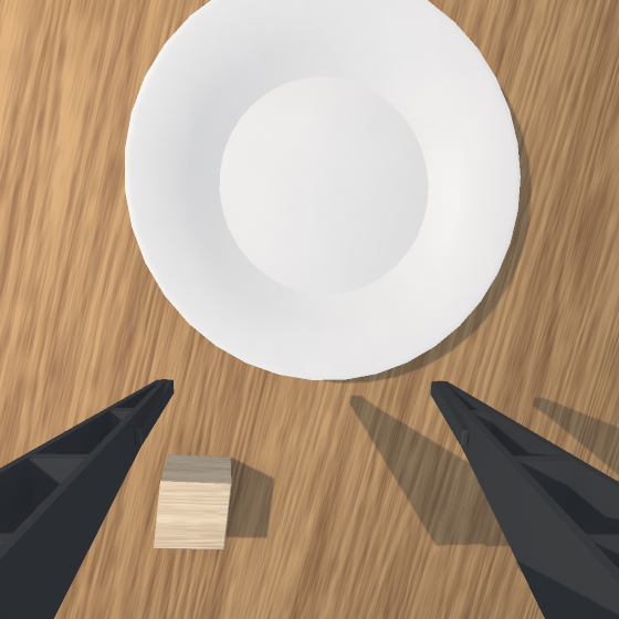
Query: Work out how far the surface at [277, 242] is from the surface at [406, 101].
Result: About 10.1 cm
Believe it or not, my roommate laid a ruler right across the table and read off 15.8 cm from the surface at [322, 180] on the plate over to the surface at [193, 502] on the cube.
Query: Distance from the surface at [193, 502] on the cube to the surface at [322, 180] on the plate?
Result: 15.8 cm
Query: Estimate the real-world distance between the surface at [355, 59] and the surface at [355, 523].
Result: About 23.3 cm
